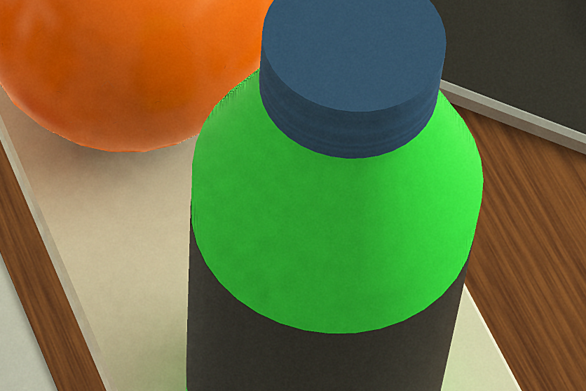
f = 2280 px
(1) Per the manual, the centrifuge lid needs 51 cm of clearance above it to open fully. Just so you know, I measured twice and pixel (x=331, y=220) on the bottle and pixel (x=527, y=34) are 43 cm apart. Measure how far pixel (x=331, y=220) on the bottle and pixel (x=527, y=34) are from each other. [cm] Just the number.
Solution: 43
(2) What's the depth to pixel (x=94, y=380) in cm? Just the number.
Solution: 84.3
